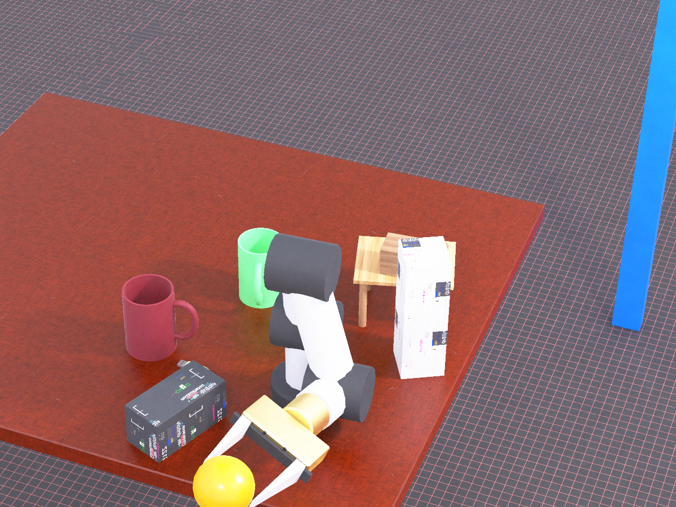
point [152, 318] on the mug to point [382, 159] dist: 1.92 metres.
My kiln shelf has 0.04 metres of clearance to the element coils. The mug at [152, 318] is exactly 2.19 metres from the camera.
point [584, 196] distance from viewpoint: 3.8 metres.
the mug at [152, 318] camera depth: 2.19 metres.
